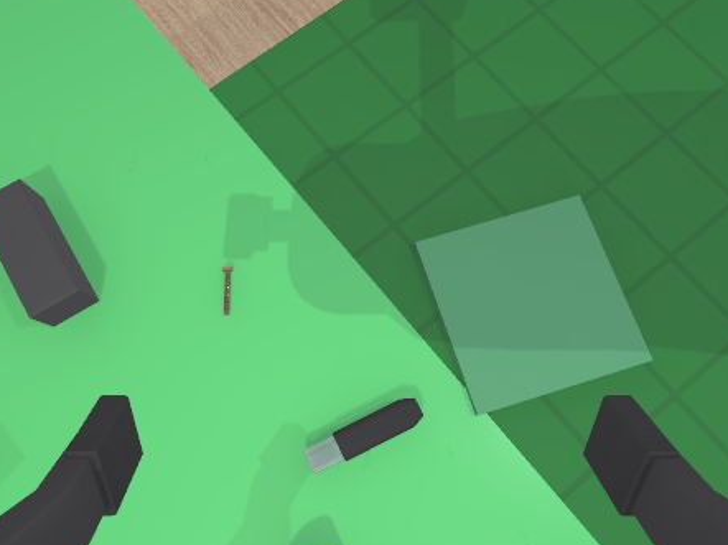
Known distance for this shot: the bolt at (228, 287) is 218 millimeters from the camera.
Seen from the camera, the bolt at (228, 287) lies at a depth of 218 millimeters.
